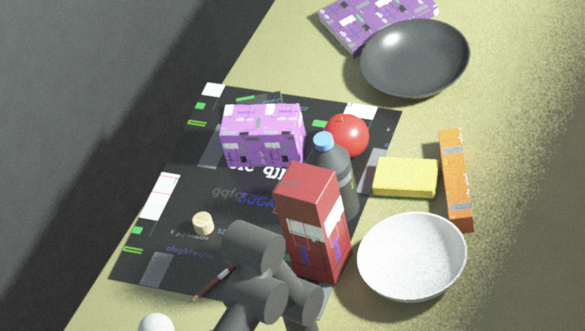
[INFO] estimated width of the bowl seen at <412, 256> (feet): 0.6
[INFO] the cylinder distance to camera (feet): 8.1
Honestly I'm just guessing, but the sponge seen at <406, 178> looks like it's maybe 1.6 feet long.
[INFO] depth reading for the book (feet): 9
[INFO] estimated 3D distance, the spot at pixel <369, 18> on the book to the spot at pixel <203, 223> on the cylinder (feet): 1.7
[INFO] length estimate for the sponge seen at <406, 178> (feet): 0.3
